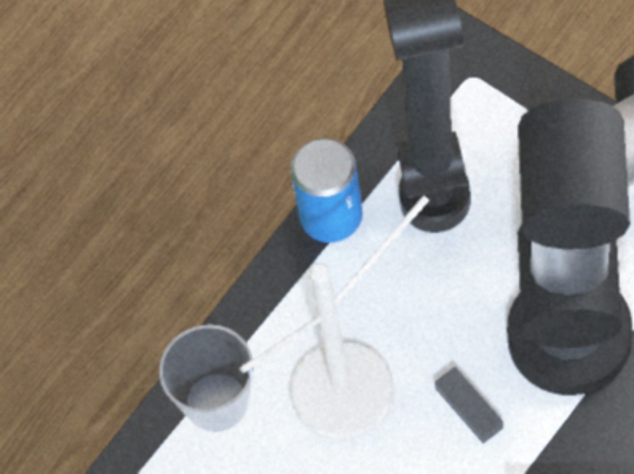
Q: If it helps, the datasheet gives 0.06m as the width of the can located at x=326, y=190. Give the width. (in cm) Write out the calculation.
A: Actual size = 6.0 cm, as given
There's nothing to calculate: the width is 6.0 cm.
